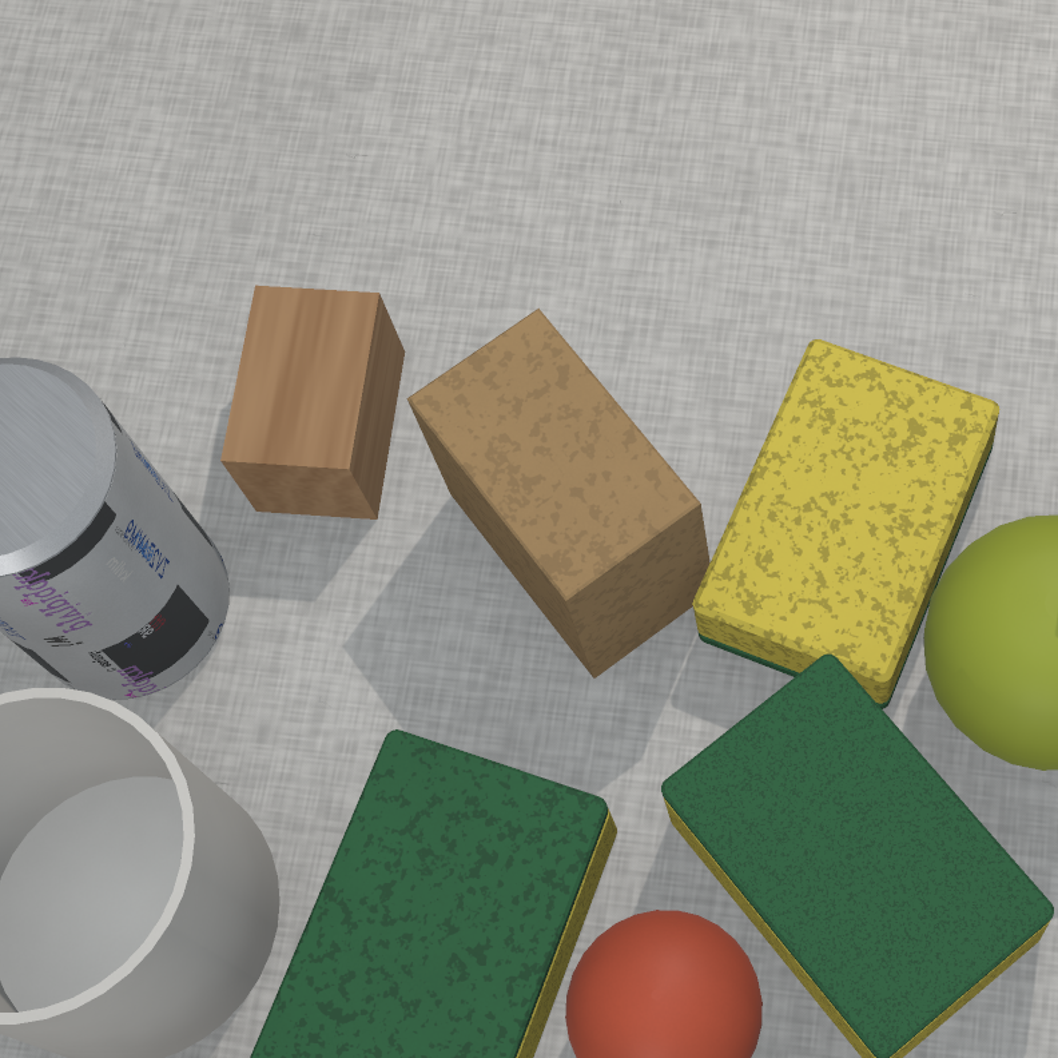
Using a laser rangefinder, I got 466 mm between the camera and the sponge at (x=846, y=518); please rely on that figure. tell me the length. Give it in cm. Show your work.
Depth ≈ 46.6 cm (given)
Edge pixels: (783, 672), (905, 370)
Size in pixels = √((905 - 783)² + (672 - 370)²) = 326 px
Focal length ≈ 2030 px
Actual size = depth · size in pixels / focal length = 46.6 · 326 / 2030 = 7.5 cm
